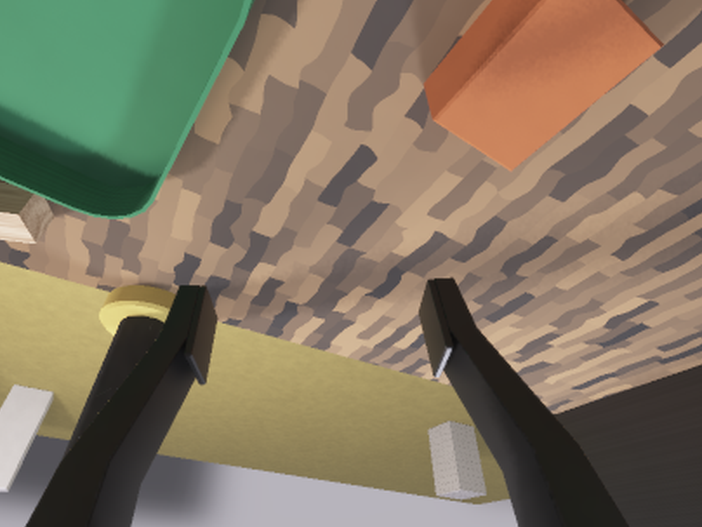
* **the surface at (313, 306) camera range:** 37 cm
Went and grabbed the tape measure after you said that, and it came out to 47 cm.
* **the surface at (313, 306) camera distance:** 47 cm
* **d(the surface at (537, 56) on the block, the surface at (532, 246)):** 22 cm
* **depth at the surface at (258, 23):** 23 cm
